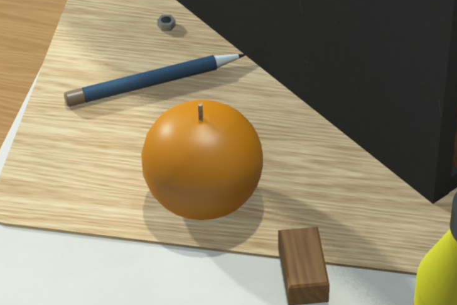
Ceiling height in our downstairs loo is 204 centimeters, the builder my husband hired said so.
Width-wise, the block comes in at 2.2 centimeters.
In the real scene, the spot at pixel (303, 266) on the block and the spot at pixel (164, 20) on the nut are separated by 22.7 centimeters, point to point.
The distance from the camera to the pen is 94.9 centimeters.
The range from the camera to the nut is 99.6 centimeters.
